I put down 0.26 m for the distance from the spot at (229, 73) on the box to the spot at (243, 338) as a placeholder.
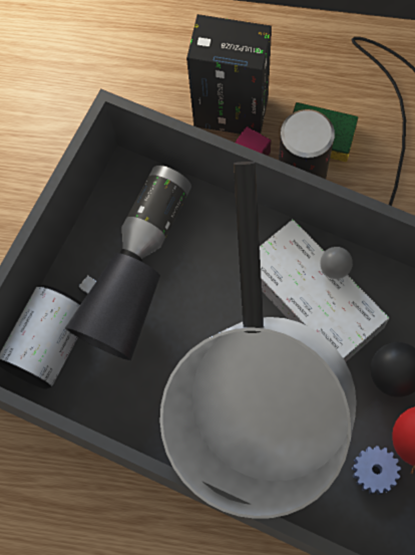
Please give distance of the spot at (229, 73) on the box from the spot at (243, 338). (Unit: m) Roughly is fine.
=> Approx. 0.33 m
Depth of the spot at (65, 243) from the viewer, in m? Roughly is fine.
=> Approx. 1.2 m
